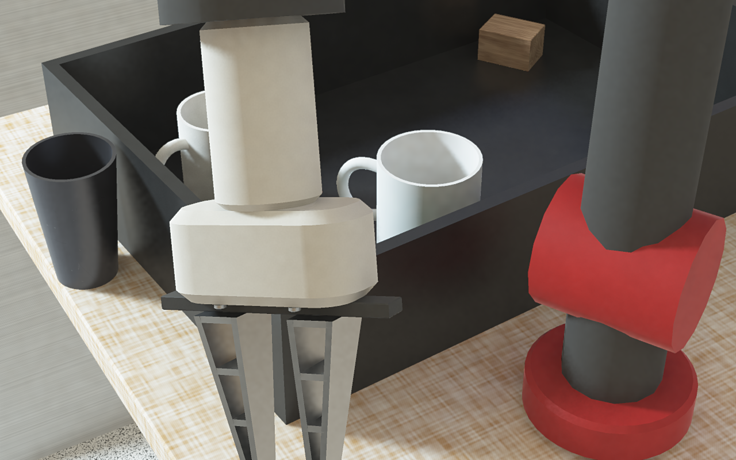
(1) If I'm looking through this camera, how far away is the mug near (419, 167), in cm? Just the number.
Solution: 111.1
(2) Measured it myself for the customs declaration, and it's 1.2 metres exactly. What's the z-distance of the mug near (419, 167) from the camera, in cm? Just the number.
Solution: 120
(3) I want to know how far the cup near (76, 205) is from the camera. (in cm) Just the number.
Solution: 108.2
